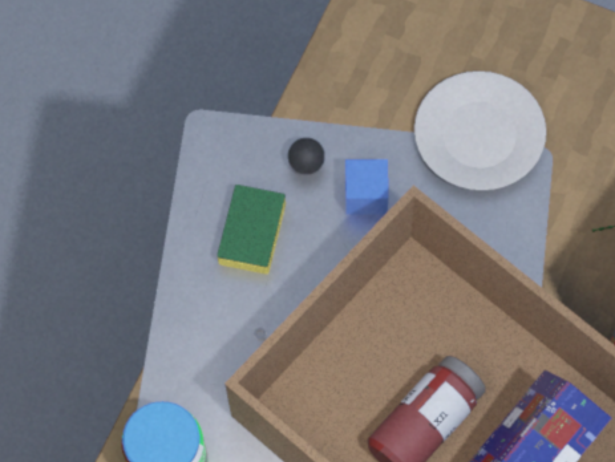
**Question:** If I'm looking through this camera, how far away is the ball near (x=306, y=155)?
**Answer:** 2.15 meters

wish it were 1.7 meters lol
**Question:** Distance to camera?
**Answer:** 2.15 meters

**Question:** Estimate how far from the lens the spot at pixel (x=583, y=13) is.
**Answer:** 2.26 meters

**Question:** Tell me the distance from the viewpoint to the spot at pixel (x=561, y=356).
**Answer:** 2.09 meters

